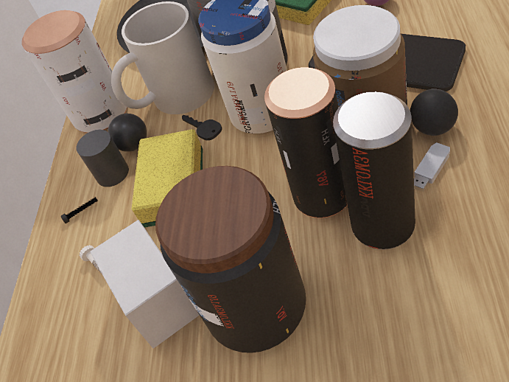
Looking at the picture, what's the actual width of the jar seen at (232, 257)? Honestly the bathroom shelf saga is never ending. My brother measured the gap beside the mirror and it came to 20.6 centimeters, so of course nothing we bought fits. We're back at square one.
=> 7.7 centimeters
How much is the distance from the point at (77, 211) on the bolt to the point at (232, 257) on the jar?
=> 27.3 centimeters
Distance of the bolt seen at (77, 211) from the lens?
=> 57.4 centimeters
